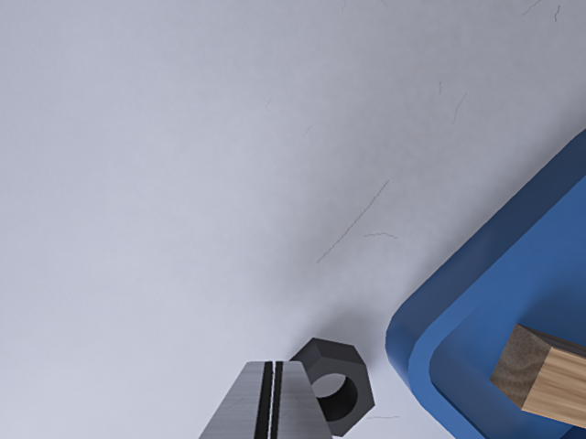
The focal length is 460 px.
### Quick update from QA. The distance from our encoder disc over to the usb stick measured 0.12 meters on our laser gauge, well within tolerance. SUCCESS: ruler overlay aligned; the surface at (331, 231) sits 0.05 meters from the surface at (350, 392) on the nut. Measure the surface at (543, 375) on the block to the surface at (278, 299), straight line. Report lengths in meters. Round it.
Straight line: 0.08 meters.

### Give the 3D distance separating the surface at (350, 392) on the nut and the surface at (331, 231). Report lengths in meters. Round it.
It comes to 0.05 meters.

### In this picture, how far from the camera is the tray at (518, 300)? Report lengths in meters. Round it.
Depth: 0.15 meters.

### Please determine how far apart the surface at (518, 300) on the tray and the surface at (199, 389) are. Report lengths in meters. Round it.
It comes to 0.11 meters.

